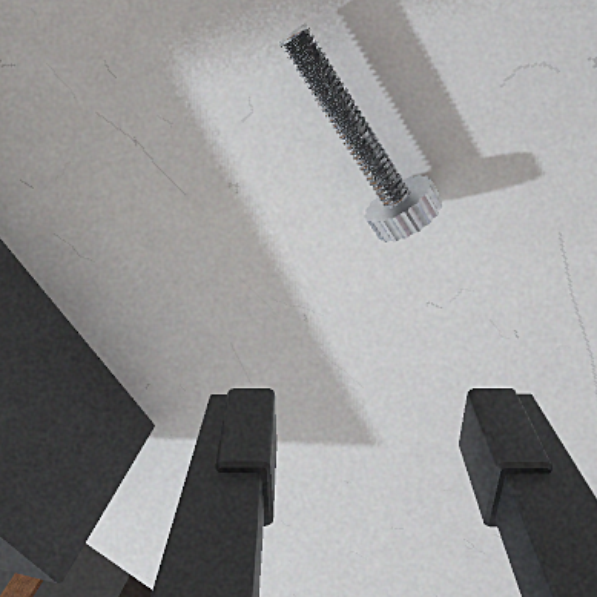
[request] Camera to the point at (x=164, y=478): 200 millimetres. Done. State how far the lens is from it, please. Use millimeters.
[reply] 200 millimetres
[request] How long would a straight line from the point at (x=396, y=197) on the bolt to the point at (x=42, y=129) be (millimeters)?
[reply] 71 millimetres
